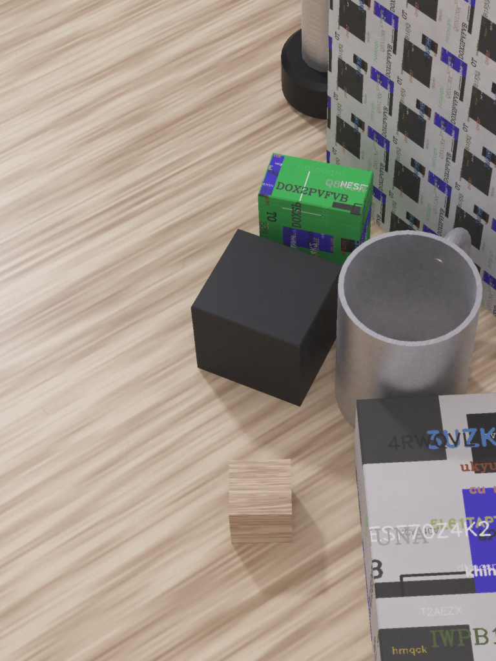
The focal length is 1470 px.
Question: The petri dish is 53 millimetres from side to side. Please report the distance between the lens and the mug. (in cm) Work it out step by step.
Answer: Physical size: about 7.7 cm
Edge pixels: (336, 326), (476, 330)
Size in the image = sqrt((476 - 336)^2 + (330 - 326)^2) = 140 px
Distance from the camera = focal length * physical size / size in the image = 1470 * 7.7 / 140 = 80.8 cm
